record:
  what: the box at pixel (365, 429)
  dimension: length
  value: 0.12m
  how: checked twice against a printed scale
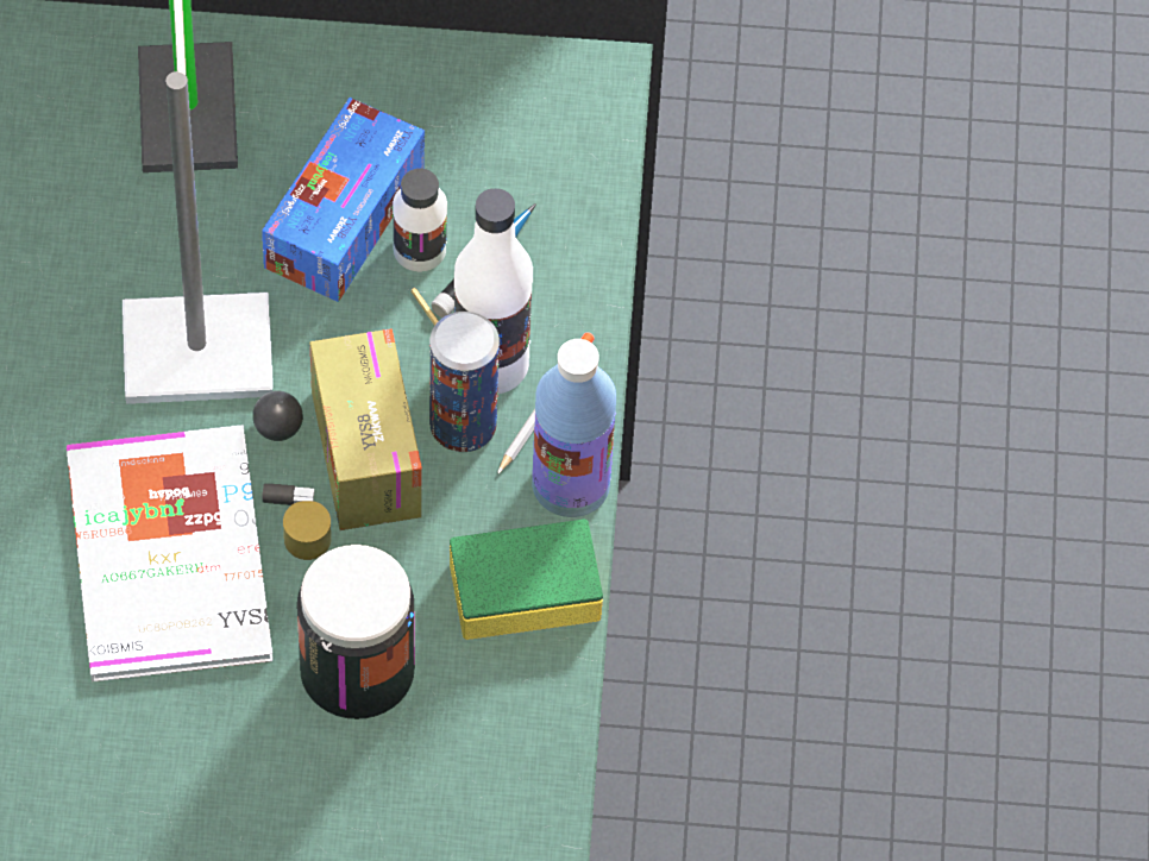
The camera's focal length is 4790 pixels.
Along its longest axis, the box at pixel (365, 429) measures 0.12m.
